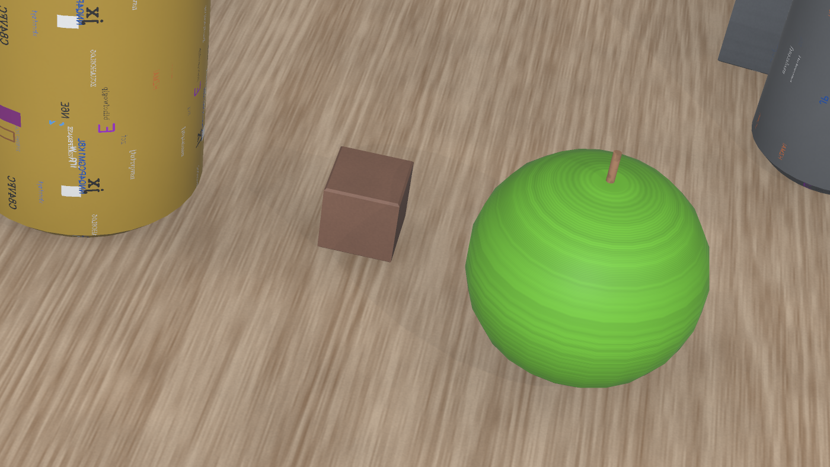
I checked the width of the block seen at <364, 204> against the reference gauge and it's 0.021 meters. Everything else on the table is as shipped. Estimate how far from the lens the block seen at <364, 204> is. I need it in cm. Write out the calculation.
Real span = 2.1 cm (as stated)
Edges: (323, 194), (405, 212)
Apparent span = sqrt((405 - 323)^2 + (212 - 194)^2) = 84 px
Focal length ≈ 1550 px
Depth = focal length * real span / apparent span = 1550 * 2.1 / 84 = 38.8 cm
